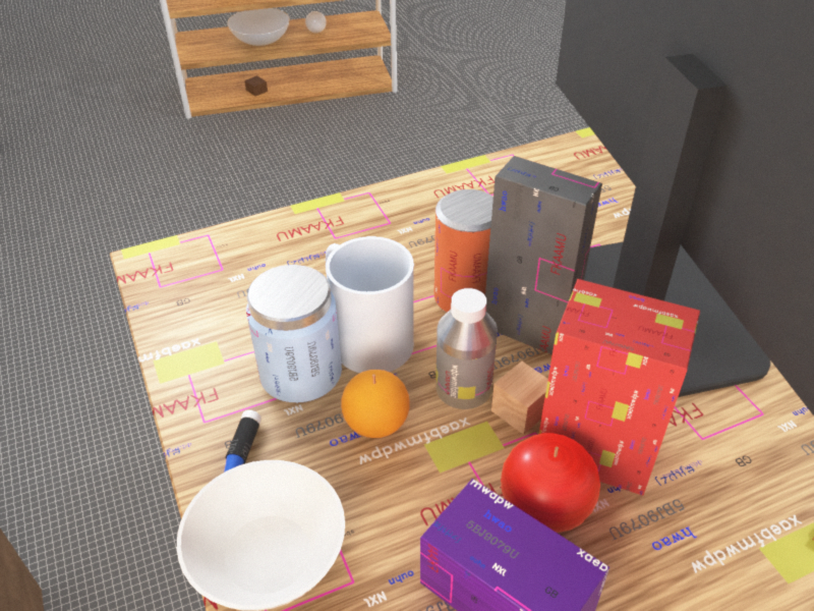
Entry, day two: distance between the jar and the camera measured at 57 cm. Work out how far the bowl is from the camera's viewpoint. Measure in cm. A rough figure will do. Around 54 cm.
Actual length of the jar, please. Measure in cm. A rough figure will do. Around 10 cm.
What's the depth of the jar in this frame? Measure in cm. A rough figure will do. 57 cm.
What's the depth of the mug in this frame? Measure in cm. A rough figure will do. Around 60 cm.
